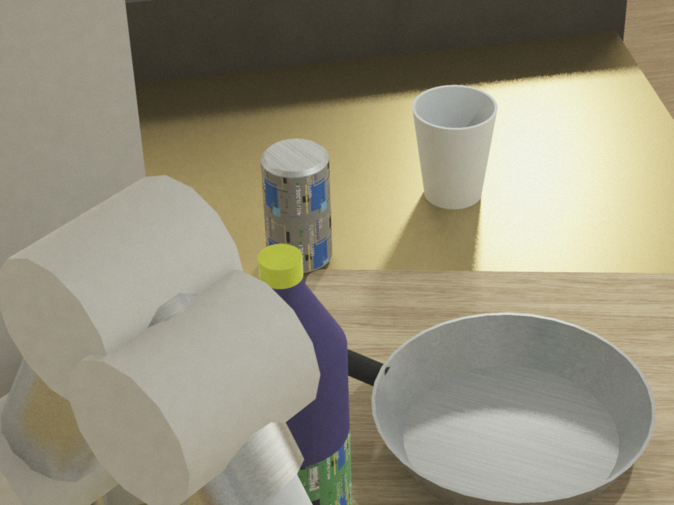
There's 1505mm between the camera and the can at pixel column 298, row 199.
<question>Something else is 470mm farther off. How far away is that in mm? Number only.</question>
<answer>1975</answer>
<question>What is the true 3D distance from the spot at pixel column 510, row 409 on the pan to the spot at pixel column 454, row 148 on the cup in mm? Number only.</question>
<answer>318</answer>
